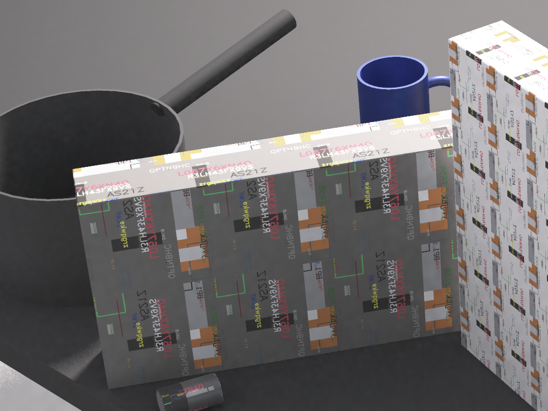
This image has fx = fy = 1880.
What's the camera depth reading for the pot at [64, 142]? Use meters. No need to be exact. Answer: ~1.8m
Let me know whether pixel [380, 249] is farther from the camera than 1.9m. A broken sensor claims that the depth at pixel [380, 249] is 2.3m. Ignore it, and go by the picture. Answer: nope
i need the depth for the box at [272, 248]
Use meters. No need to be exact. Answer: ~1.5m
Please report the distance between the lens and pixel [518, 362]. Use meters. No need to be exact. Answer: ~1.5m
